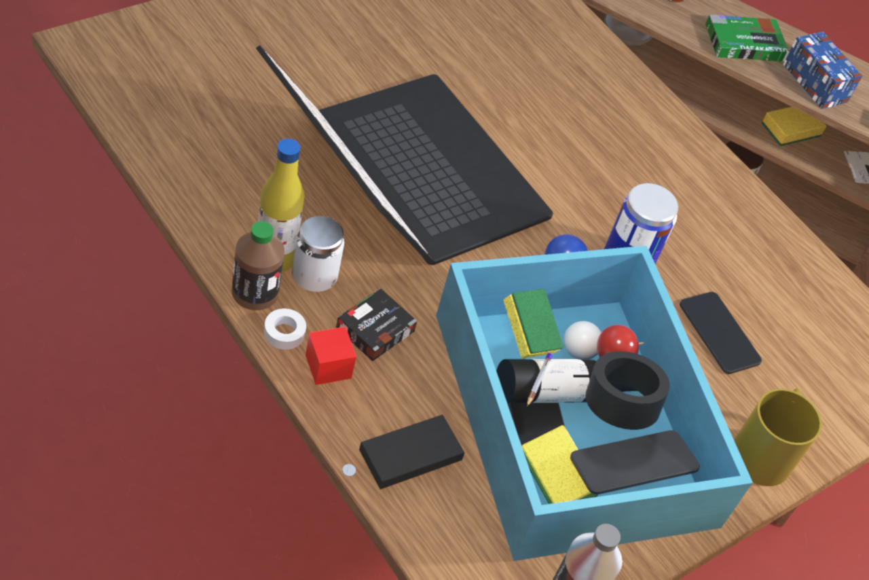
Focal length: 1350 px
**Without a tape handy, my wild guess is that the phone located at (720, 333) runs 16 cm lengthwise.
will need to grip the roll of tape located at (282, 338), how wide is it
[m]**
~0.06 m.

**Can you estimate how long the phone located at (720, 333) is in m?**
~0.14 m.

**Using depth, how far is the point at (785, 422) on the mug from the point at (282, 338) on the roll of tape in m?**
~0.71 m.

